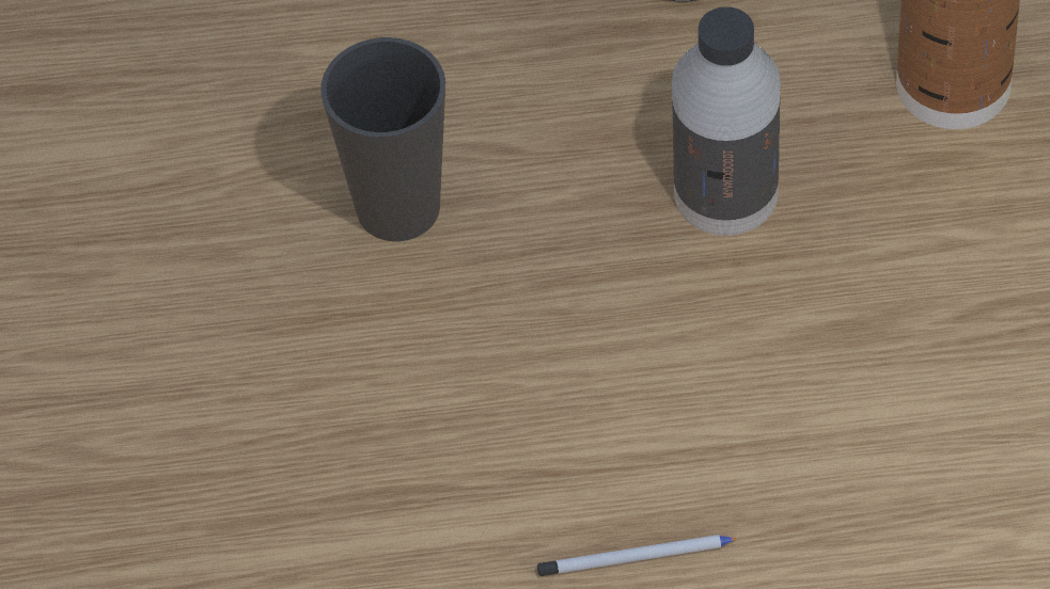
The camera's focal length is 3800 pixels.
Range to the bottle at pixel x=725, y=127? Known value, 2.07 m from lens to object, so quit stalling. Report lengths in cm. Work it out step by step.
Distance from the camera ≈ 207.0 cm (as stated)
Answer: 207.0 cm
